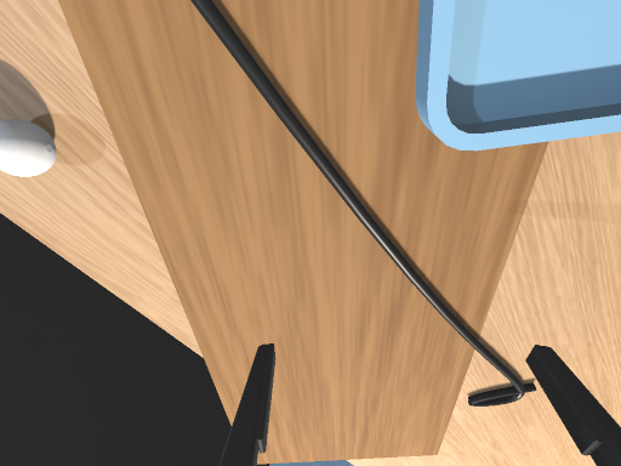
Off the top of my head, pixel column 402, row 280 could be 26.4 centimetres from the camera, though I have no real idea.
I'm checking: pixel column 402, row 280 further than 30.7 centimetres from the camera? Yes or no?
no

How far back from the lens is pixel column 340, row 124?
Looks like 15.4 centimetres.

